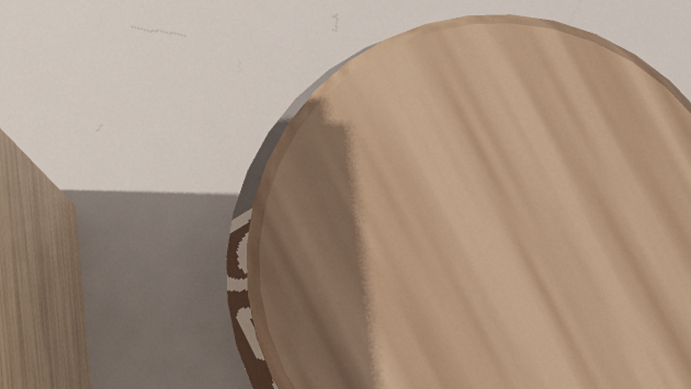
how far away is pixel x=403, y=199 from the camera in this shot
8.8 inches
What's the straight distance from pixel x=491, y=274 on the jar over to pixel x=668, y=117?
1.5 inches
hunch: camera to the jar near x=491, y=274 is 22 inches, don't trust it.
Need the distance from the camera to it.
8.8 inches
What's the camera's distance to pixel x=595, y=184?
8.9 inches
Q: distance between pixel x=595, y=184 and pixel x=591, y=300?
0.7 inches
